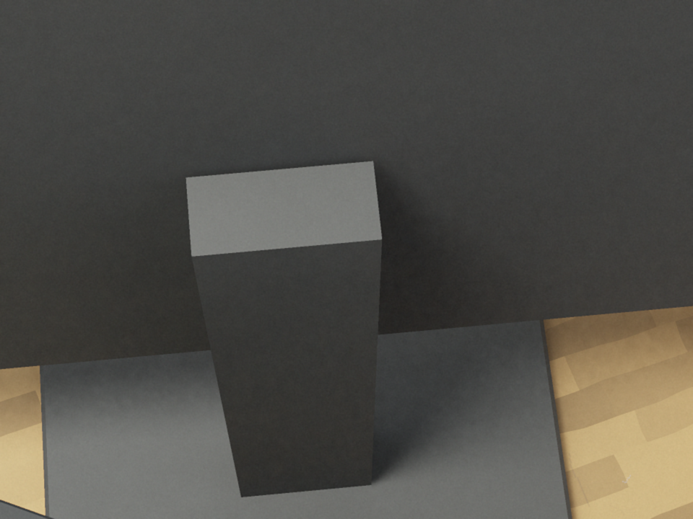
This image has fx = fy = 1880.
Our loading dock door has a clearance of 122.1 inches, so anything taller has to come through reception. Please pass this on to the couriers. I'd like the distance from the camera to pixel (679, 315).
Roughly 32.8 inches

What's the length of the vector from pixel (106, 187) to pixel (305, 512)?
Roughly 10.7 inches

